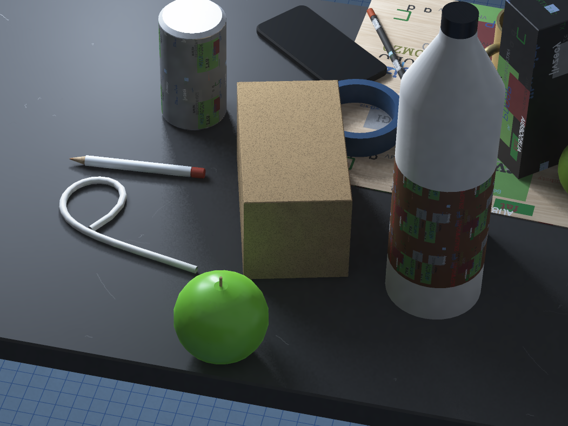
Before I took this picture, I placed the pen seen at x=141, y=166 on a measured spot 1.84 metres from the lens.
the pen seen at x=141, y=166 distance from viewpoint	1.84 metres.
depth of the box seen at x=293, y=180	1.7 metres.
